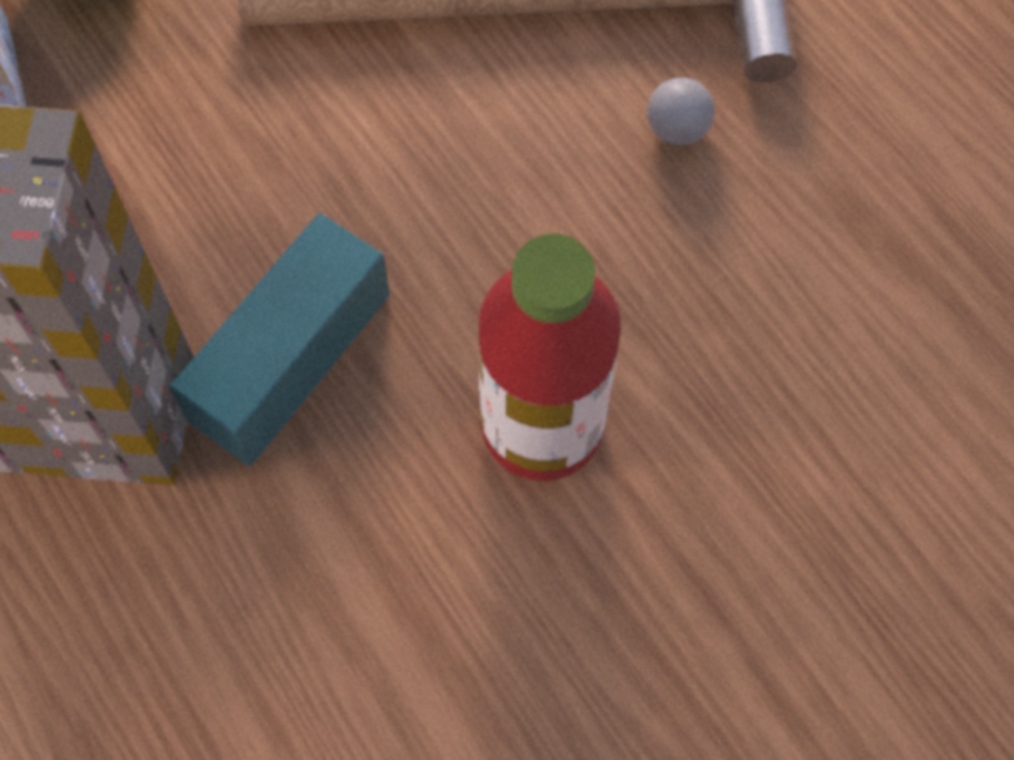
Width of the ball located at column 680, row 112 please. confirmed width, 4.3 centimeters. 4.3 centimeters
